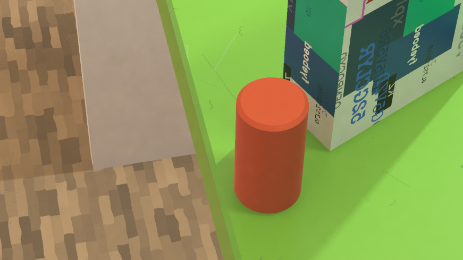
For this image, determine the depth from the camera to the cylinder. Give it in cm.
About 40.8 cm.

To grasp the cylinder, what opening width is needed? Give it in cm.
My estimate is 2.4 cm.

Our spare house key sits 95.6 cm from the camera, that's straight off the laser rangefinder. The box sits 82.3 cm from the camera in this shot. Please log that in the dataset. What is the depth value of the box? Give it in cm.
It's 82.3 cm away.

